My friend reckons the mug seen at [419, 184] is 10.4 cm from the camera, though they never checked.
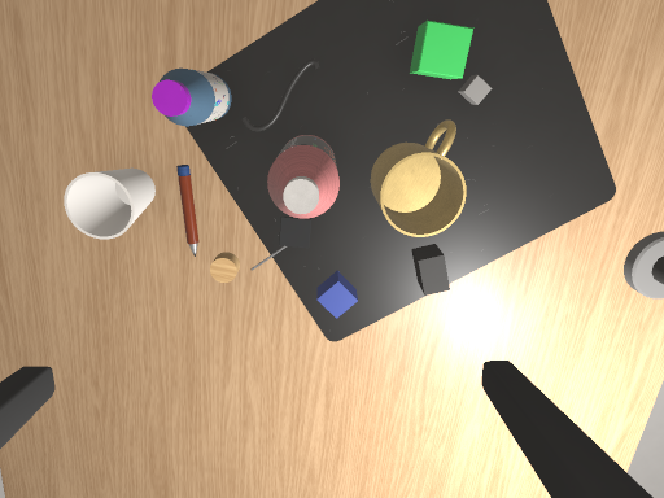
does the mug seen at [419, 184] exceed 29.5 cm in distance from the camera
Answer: yes
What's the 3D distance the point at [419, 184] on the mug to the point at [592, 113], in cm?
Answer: 22.1
